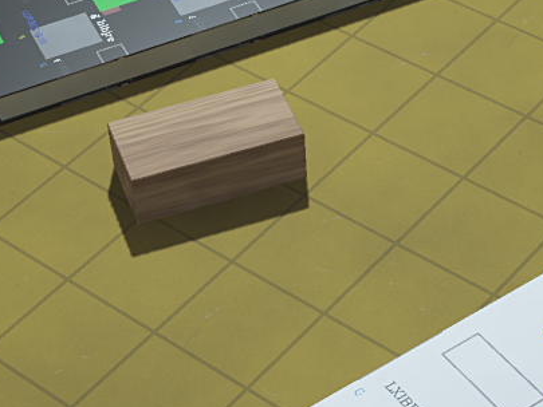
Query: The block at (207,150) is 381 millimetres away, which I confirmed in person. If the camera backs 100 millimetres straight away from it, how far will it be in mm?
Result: 481
